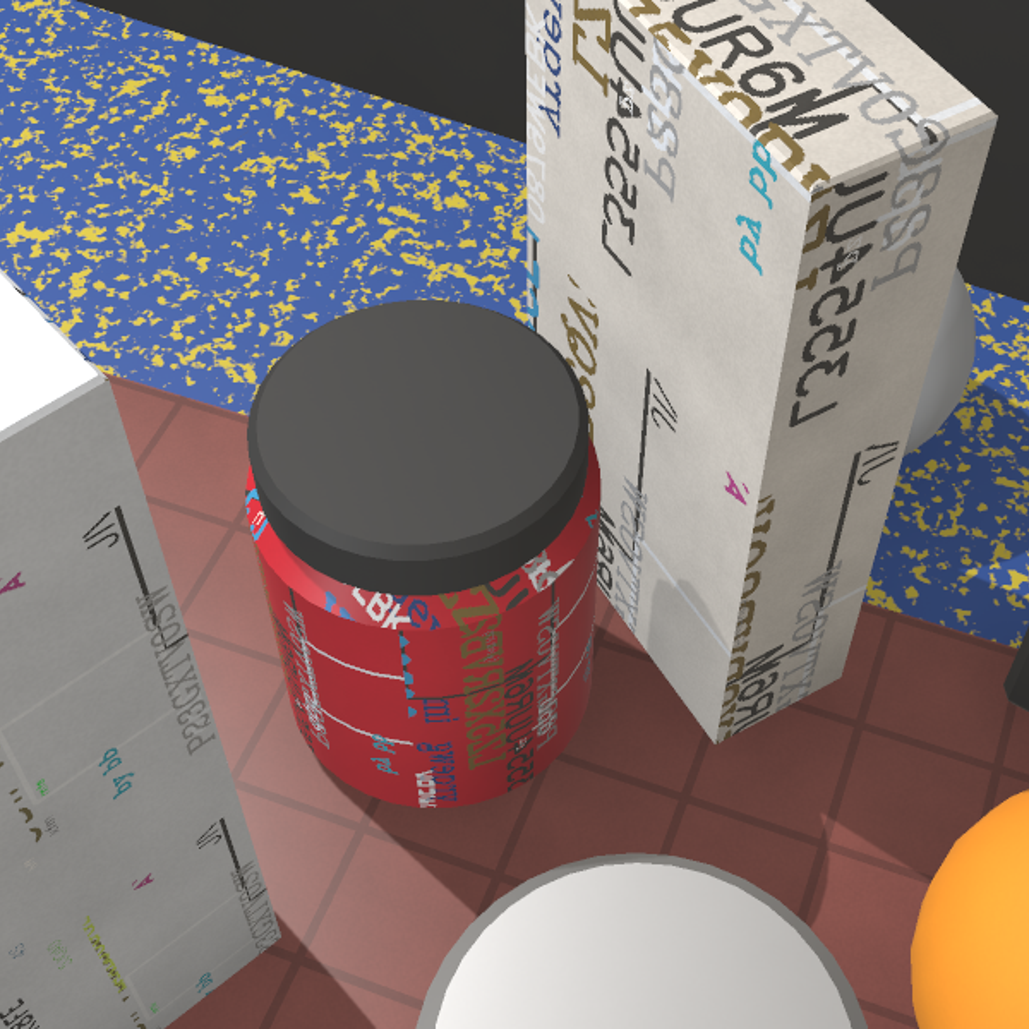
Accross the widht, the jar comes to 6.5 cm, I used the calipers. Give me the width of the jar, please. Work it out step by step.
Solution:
Physical size: about 6.5 cm (your figure)
So the width is 6.5 cm.
